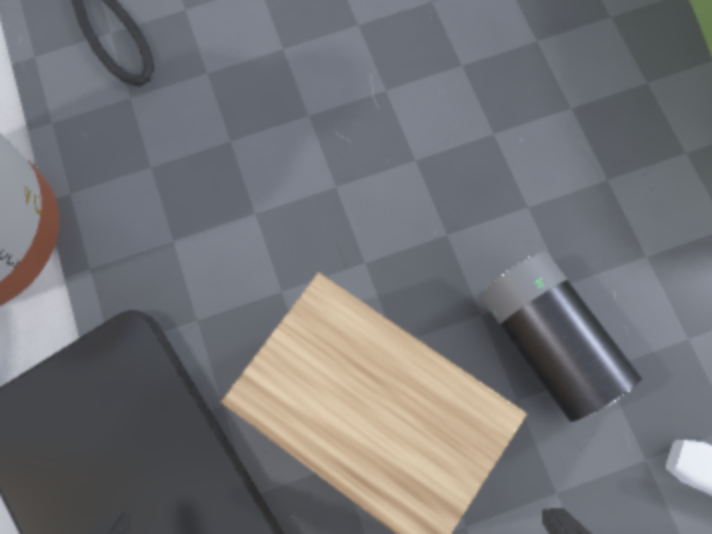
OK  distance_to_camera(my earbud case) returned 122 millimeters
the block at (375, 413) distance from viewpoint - 173 millimeters
